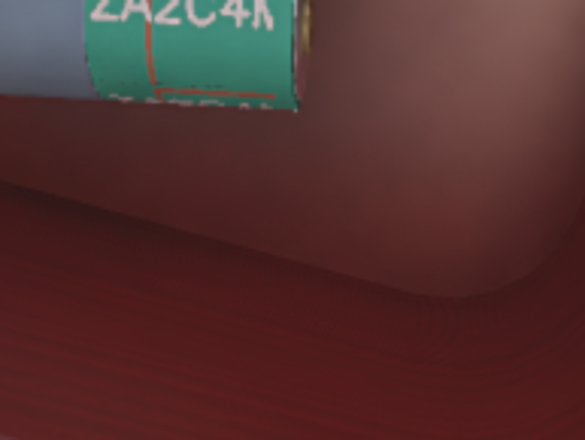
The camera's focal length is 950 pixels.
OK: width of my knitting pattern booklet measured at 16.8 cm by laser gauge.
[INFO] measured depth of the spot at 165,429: 11.9 cm
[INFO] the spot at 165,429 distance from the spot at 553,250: 8.2 cm
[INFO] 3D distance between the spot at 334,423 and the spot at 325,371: 1.3 cm
